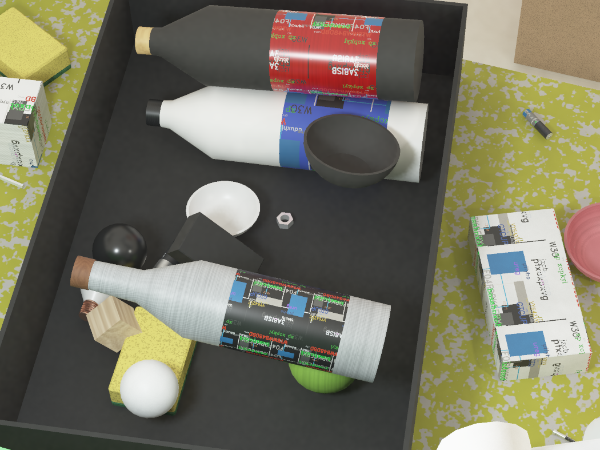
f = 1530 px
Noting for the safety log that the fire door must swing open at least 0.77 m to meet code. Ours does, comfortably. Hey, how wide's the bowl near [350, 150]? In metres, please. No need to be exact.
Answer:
about 0.1 m
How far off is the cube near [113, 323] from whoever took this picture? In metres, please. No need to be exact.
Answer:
about 1.5 m
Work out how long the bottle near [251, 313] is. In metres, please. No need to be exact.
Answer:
about 0.3 m
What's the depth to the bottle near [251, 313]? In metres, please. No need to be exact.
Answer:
about 1.4 m
